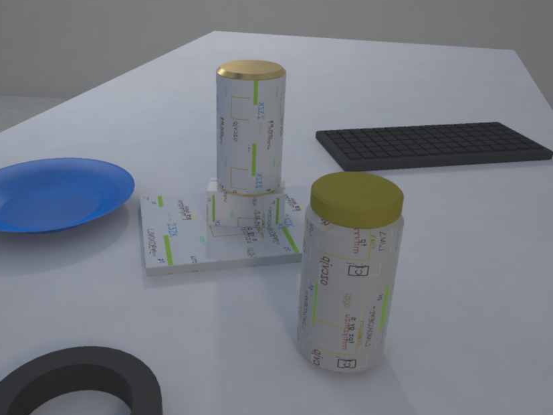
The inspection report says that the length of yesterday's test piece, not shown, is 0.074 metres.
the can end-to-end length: 0.131 metres.
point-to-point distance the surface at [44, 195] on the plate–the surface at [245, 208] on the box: 0.251 metres.
